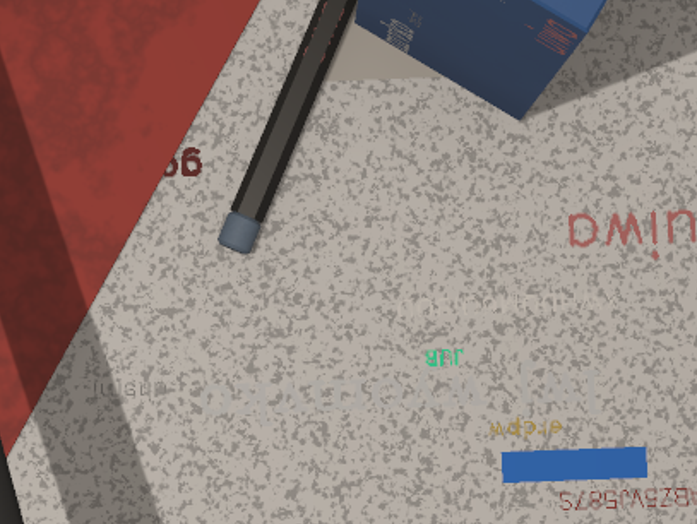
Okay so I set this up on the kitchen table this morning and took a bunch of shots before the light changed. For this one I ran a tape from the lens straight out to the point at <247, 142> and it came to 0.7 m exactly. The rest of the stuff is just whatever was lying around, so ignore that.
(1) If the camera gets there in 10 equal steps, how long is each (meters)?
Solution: 0.07 m
